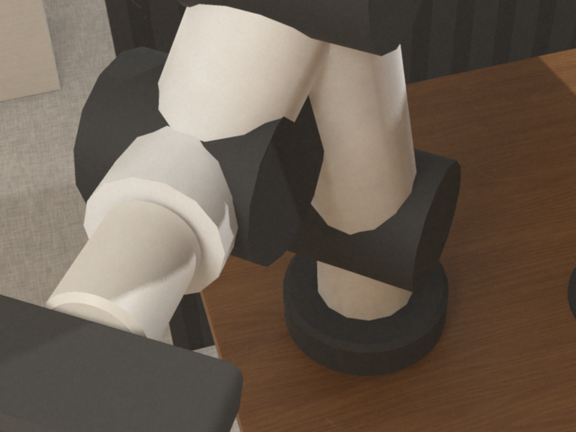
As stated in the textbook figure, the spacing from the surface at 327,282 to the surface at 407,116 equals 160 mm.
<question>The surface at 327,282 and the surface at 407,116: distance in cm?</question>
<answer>It comes to 16 cm.</answer>
